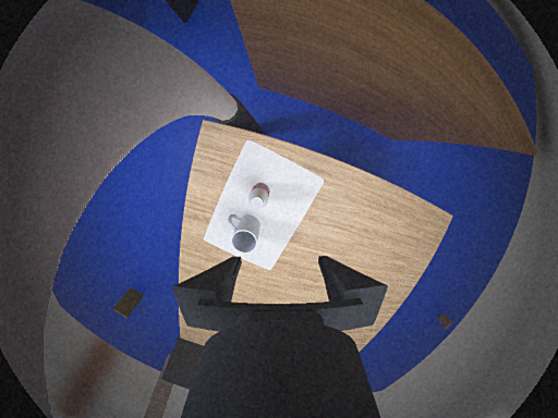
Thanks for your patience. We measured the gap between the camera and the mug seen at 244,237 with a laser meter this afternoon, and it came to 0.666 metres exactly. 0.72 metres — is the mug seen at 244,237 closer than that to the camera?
Yes
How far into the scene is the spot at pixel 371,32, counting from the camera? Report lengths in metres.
Around 0.332 metres
